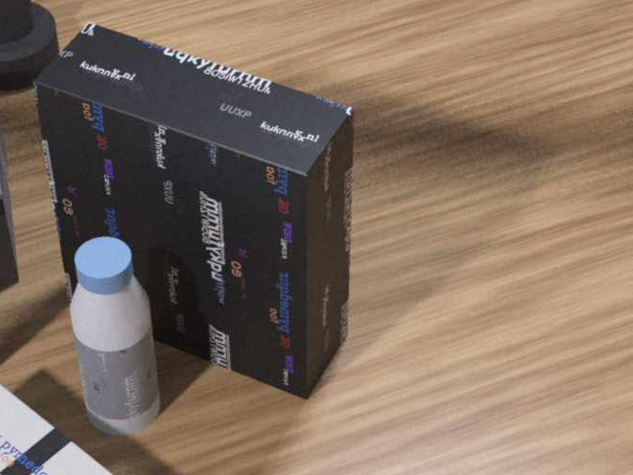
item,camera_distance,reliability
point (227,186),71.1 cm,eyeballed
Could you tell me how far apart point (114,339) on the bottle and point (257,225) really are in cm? 10 cm
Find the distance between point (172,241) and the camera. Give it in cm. 88.3 cm
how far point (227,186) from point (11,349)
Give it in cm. 21.2 cm
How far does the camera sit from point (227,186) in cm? 82.8 cm
